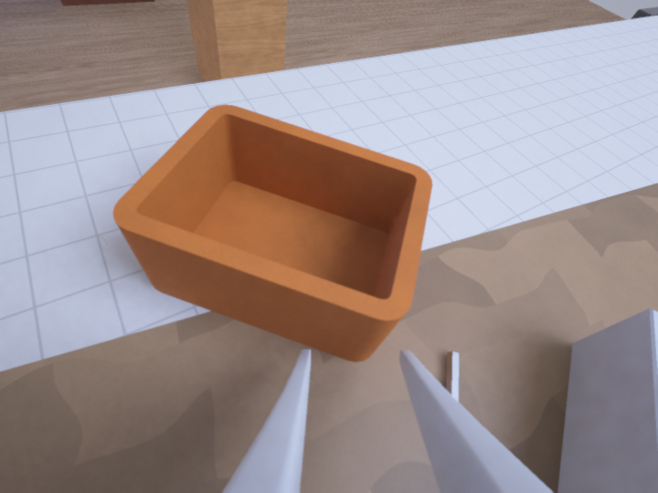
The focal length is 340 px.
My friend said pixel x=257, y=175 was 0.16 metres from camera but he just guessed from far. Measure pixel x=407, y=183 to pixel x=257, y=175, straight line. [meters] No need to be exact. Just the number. 0.08
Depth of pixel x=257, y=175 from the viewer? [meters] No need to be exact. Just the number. 0.18
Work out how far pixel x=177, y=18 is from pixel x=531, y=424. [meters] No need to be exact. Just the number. 2.51
